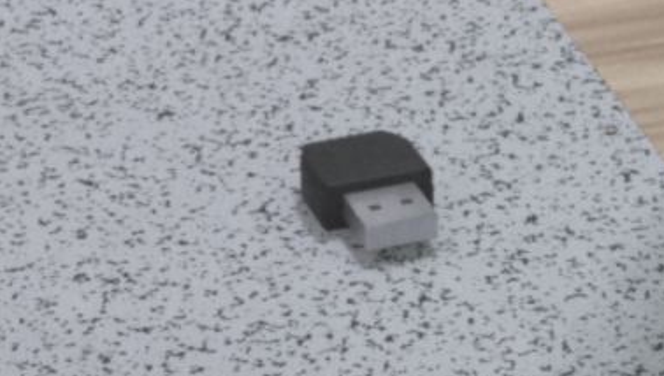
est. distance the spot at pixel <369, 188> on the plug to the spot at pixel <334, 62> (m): 0.06
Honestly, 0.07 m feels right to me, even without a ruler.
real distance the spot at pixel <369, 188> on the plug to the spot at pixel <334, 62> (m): 0.06
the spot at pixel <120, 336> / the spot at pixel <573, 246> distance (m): 0.07
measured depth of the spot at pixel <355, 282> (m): 0.74
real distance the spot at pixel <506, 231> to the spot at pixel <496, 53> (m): 0.07
